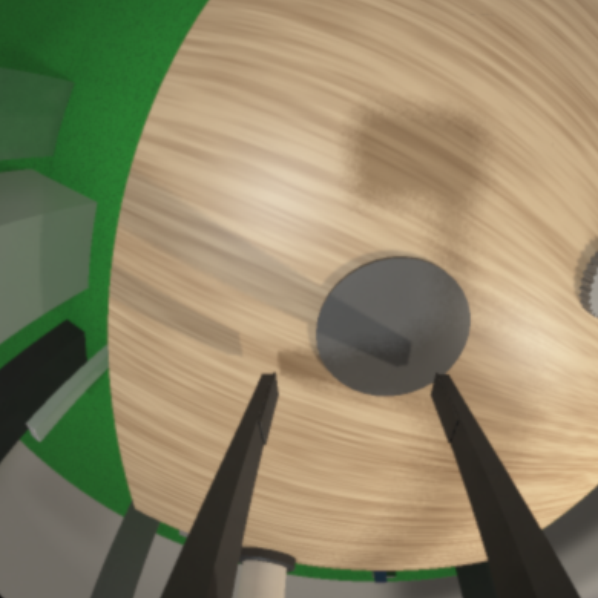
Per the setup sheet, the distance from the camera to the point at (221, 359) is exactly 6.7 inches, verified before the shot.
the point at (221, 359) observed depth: 6.7 inches
